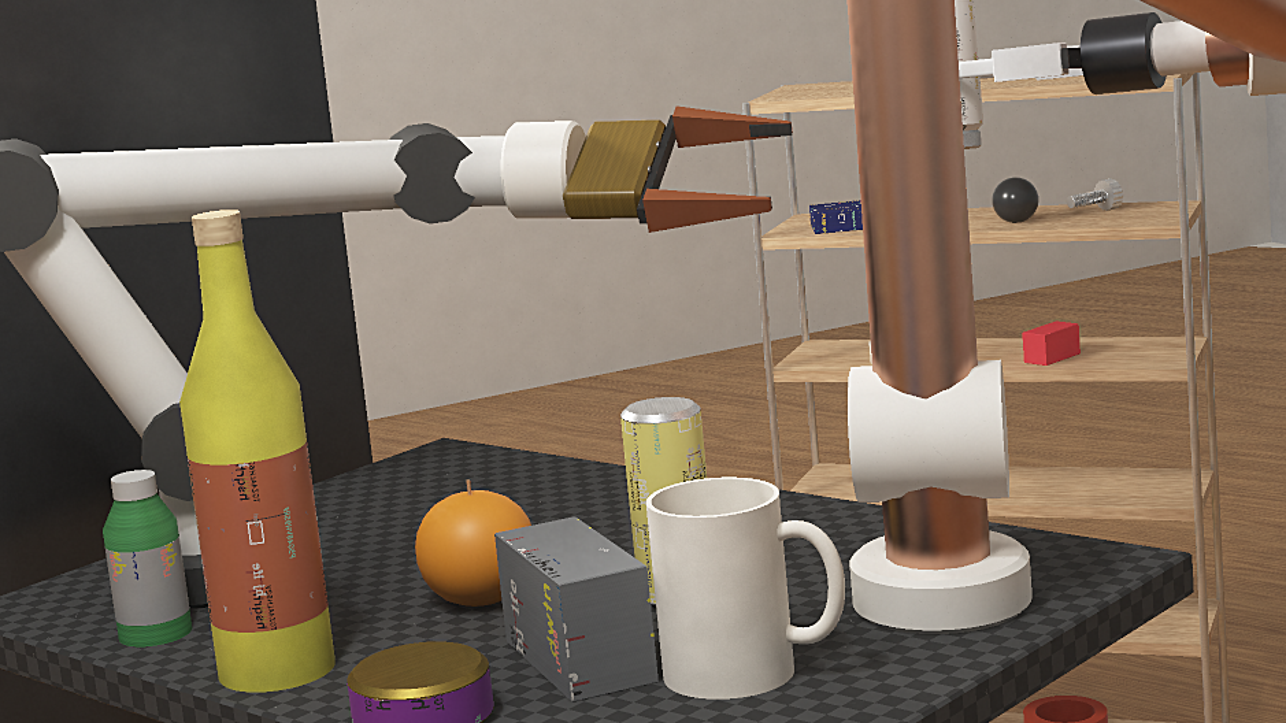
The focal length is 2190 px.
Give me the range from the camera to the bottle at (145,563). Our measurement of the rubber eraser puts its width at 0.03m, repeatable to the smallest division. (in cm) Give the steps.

Physical span ≈ 5.0 cm
Edges: (107, 563), (181, 552)
Span in the image = √((181 − 107)² + (563 − 552)²) = 75 px
Depth = focal length × physical span / span in the image = 2190 × 5.0 / 75 = 146.0 cm
